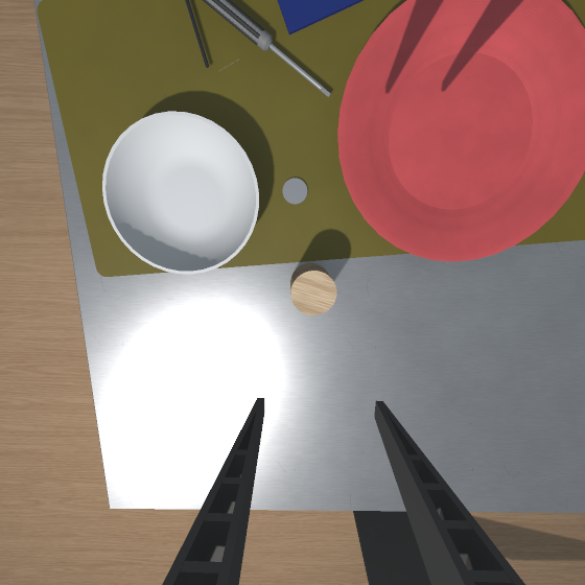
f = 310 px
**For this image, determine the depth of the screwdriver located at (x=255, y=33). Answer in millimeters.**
~273 mm

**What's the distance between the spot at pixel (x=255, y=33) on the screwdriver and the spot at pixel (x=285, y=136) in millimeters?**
~85 mm

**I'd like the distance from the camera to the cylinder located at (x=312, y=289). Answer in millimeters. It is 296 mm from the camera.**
296 mm

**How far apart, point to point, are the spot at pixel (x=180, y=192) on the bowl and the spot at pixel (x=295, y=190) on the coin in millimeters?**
~118 mm

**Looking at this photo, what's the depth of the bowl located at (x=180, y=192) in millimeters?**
~318 mm

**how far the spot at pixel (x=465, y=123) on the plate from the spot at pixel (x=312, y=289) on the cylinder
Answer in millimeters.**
~222 mm

